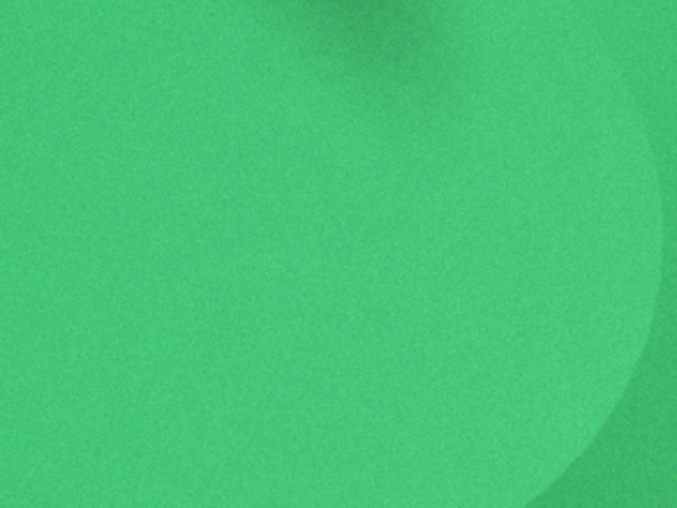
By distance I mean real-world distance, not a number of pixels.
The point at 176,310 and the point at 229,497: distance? around 3cm
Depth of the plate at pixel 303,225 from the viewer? around 19.2cm
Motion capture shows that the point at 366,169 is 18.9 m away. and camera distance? Roughly 18.9cm. The 18.9 m figure must have the wrong number or unit.
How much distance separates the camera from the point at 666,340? around 19.6cm
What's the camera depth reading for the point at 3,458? around 20.5cm
